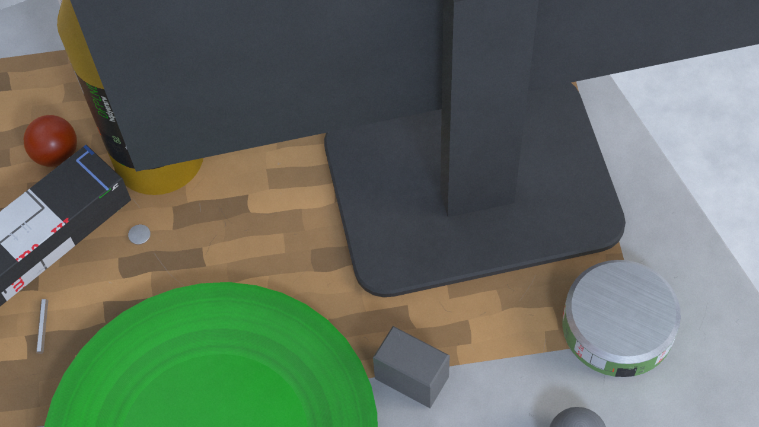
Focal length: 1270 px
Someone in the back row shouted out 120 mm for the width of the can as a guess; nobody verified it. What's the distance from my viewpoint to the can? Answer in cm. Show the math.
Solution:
True size ≈ 8.4 cm
Endpoints: (566, 298), (675, 338)
Size in the image = √((675 − 566)² + (338 − 298)²) = 116 px
Depth = focal length × true size / size in the image = 1270 × 8.4 / 116 = 92.0 cm
